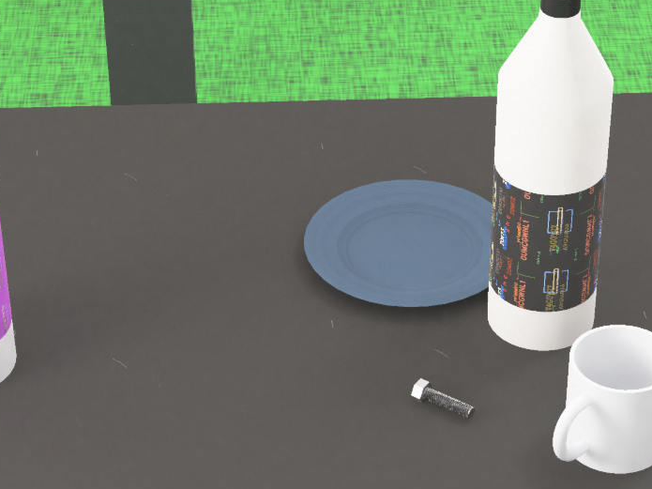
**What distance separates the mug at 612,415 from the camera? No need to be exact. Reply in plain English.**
It's about 1.6 meters away.

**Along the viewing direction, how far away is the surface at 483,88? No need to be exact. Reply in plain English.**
Estimated at 3.6 meters.

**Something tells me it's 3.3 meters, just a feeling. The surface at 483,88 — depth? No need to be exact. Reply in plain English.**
Looks like 3.6 meters.

